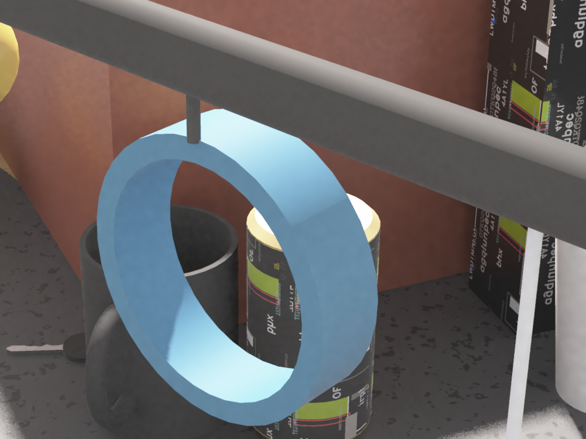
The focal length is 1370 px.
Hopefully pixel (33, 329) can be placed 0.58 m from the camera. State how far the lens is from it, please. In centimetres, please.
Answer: 80.4 centimetres
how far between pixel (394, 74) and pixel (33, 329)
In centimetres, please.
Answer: 25.8 centimetres
